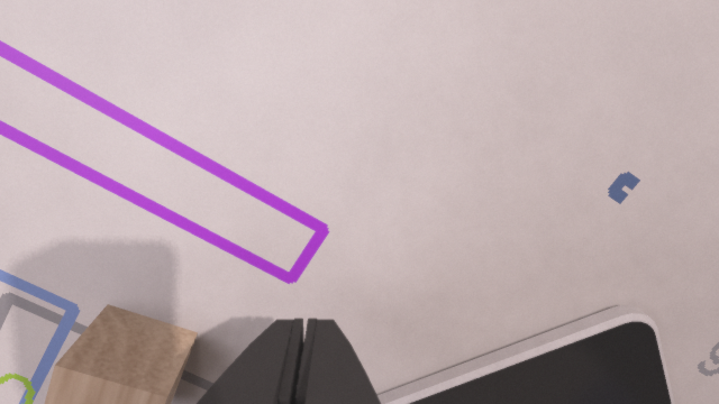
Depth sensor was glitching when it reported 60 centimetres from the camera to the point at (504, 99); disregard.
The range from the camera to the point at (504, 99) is 13 centimetres.
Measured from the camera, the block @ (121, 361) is 13 centimetres away.
